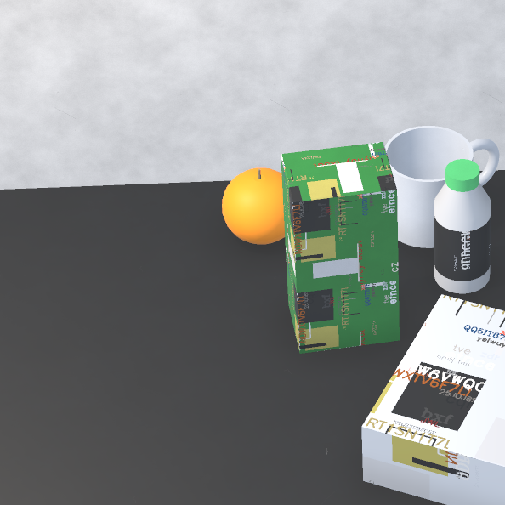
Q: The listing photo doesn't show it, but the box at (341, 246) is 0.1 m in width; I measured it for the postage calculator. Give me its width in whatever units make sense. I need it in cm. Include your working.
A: Real size = 10.0 cm, as given
So the width is 10.0 cm.
